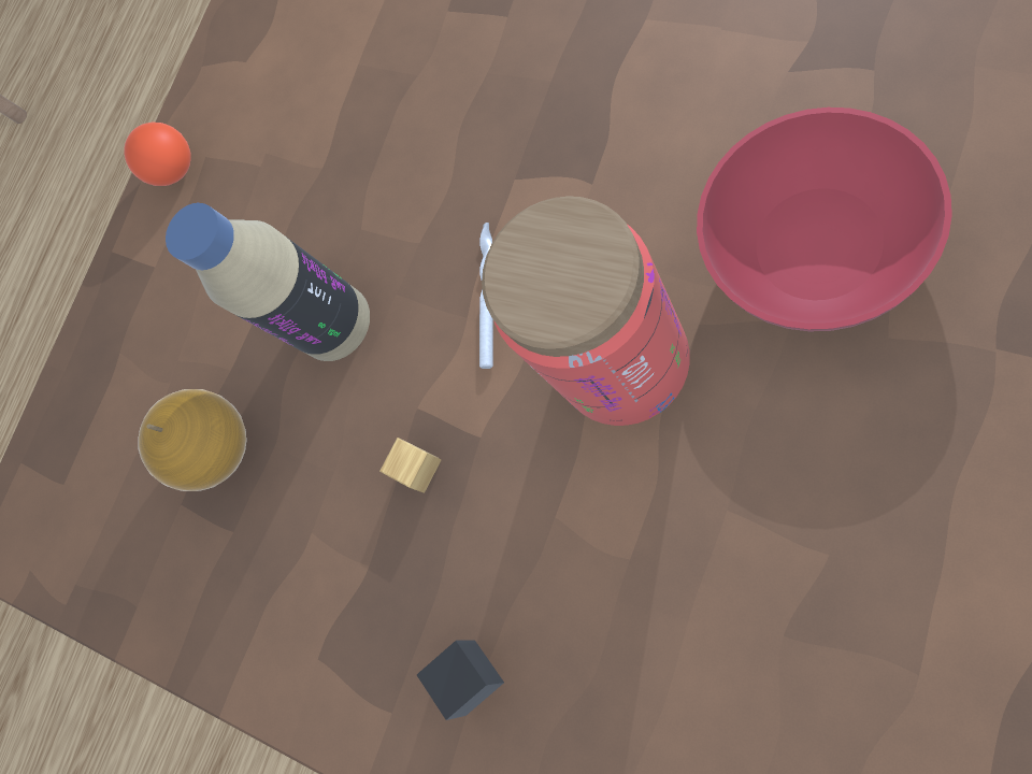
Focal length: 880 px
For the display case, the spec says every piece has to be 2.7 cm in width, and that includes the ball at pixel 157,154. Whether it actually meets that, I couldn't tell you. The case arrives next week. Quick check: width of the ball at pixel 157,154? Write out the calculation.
Depth ≈ 59.5 cm
Endpoints: (125, 154), (189, 154)
Size in pixels = 189 − 125 = 64 px
Actual size = depth × size in pixels ÷ focal length = 59.5 × 64 ÷ 880 = 4.3 cm
